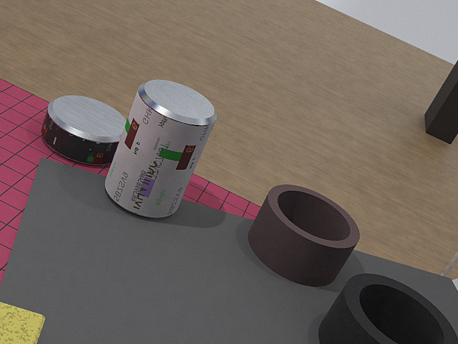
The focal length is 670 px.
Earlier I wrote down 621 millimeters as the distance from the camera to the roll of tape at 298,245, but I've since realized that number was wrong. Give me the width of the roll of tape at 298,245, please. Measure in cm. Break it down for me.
Distance from the camera ≈ 62.7 cm
Edge pixels: (259, 210), (345, 261)
Size in the image = √((345 − 259)² + (261 − 210)²) = 100 px
Actual size = distance from the camera × size in the image ÷ focal length = 62.7 × 100 ÷ 670 = 9.4 cm
